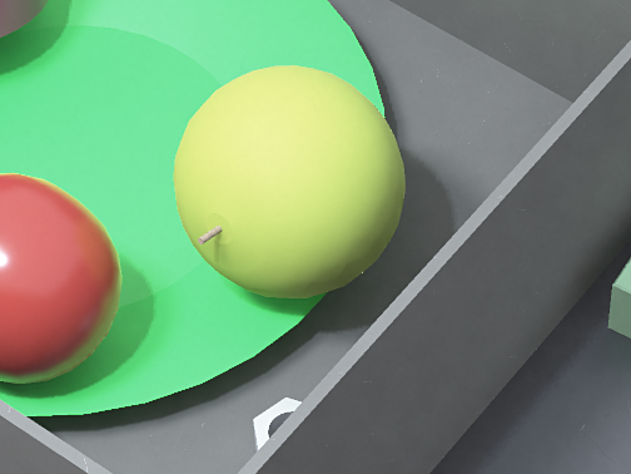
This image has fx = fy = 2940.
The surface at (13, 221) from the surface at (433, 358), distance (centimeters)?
They're about 15.2 cm apart.

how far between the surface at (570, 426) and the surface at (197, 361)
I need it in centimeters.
It's about 13.7 cm.

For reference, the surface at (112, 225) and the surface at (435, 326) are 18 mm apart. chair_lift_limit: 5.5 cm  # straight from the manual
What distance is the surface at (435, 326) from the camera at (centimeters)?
It's roughly 98.3 cm from the lens.

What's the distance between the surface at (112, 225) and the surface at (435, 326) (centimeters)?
That 18 mm doesn't fit this picture. I'd estimate 18 cm.

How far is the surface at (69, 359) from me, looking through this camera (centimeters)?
It's roughly 103.1 cm from the lens.

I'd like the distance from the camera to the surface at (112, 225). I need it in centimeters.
I'd say 111.5 cm.

